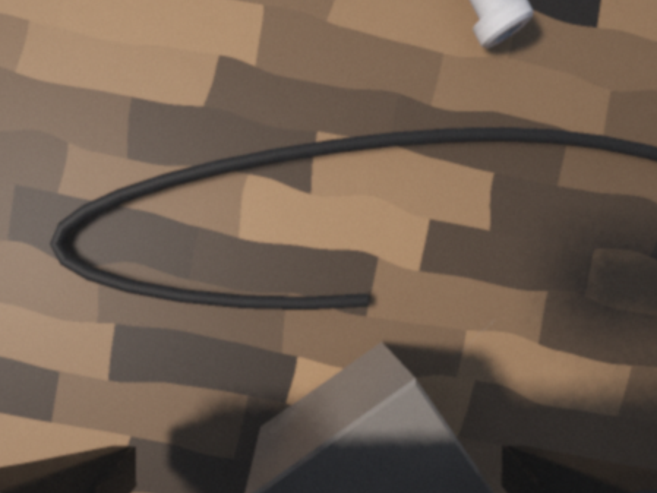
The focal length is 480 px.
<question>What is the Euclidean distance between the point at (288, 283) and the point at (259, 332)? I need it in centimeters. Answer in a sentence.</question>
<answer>Between the point at (288, 283) and the point at (259, 332), the distance is 1.7 centimetres.</answer>
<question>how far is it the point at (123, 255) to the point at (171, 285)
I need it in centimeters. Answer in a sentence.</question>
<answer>A straight line from the point at (123, 255) to the point at (171, 285) would be 1.7 centimetres long.</answer>
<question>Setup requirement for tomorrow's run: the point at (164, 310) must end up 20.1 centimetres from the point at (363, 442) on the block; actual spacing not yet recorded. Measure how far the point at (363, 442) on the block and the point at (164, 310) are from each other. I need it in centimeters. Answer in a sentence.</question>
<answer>The 3D distance between the point at (363, 442) on the block and the point at (164, 310) comes to 7.4 centimetres.</answer>
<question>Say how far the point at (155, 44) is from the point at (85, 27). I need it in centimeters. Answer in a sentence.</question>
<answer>A string stretched from the point at (155, 44) to the point at (85, 27) would measure 2.1 centimetres.</answer>
